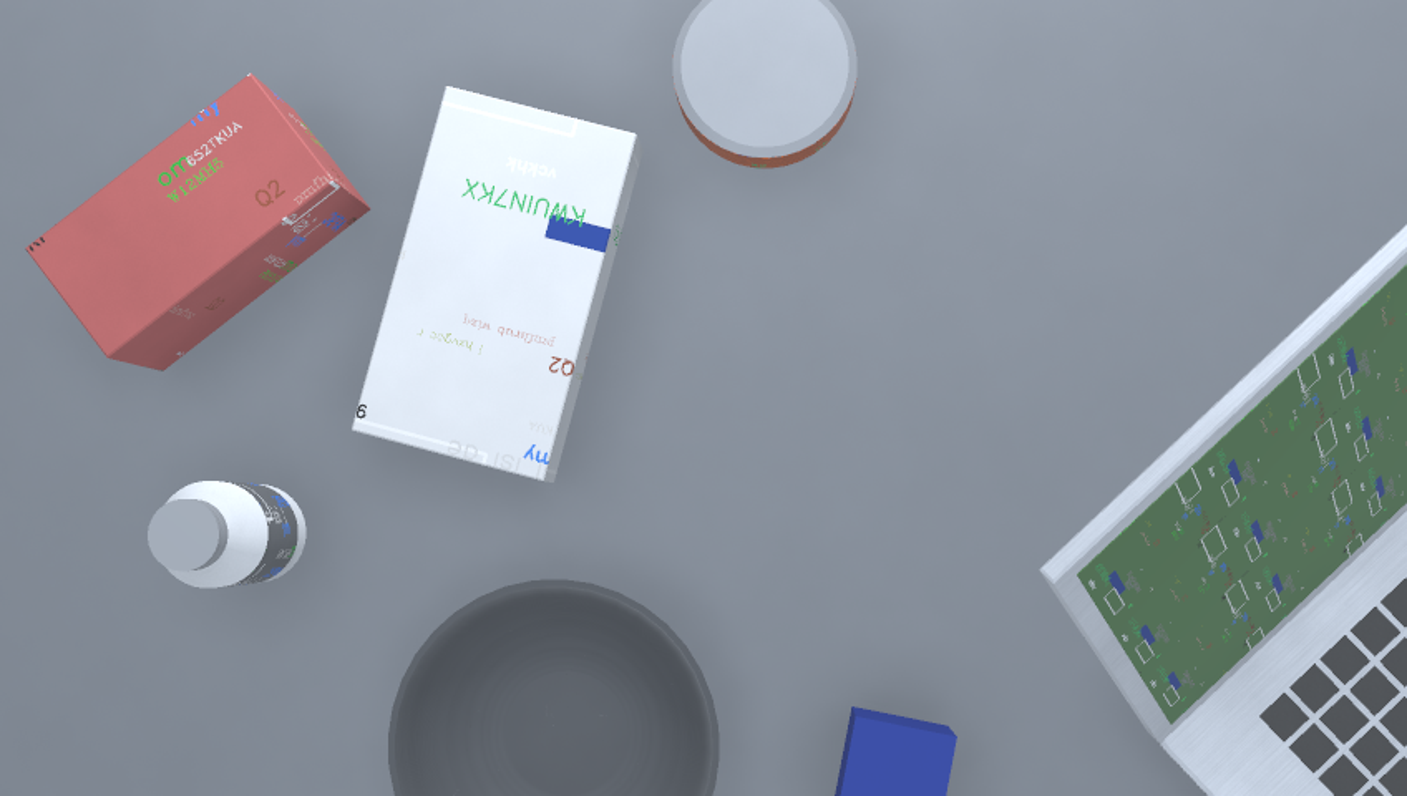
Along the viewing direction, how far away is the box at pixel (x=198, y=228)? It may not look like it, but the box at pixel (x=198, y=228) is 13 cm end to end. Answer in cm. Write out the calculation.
True span ≈ 13.0 cm (given)
Edges: (80, 320), (314, 138)
Apparent span = √((314 − 80)² + (320 − 138)²) = 296 px
Focal length ≈ 1880 px
Depth = focal length × true span / apparent span = 1880 × 13.0 / 296 = 82.6 cm
